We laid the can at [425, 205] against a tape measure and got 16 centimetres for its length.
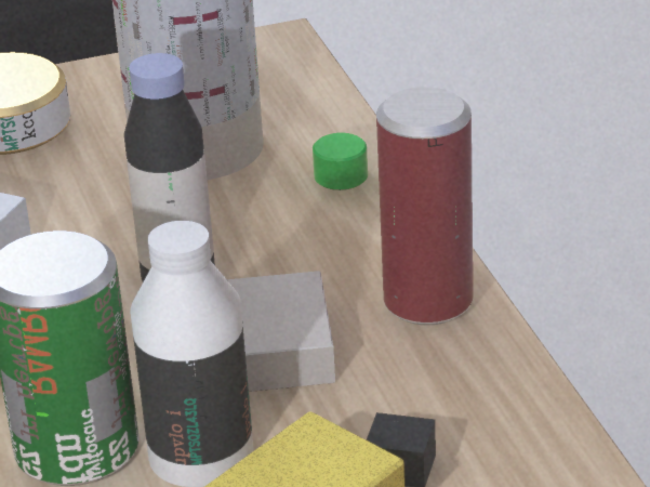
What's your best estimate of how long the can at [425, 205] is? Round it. 16 centimetres
